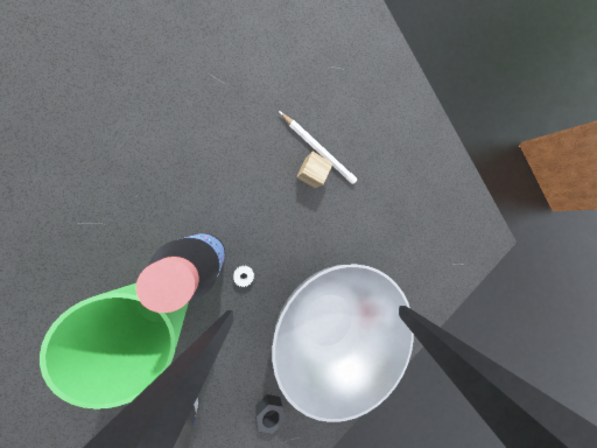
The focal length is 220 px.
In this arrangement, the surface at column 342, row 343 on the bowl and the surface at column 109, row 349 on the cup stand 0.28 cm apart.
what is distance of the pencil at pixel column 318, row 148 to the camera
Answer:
Somewhere near 29.5 cm.
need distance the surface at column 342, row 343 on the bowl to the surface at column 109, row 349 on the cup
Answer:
Roughly 25.9 cm. The 0.28 cm figure must have the wrong number or unit.
